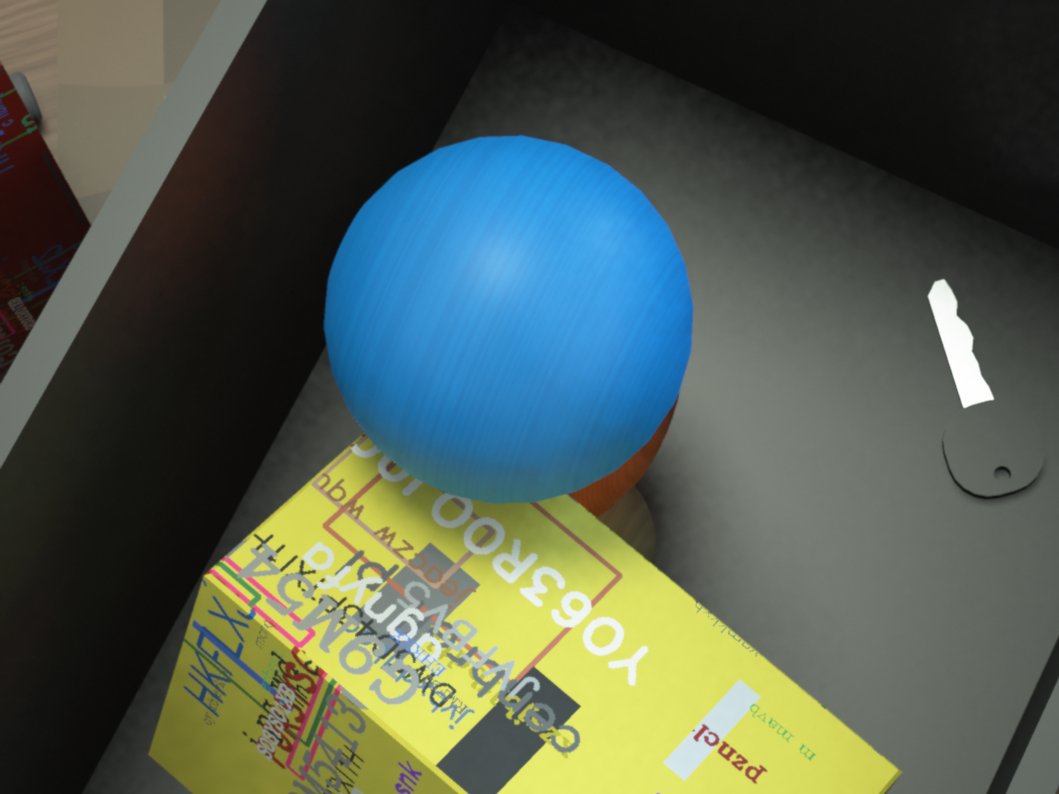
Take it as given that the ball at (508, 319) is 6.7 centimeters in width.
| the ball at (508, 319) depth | 53.9 centimeters. |
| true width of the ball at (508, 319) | 6.7 centimeters. |
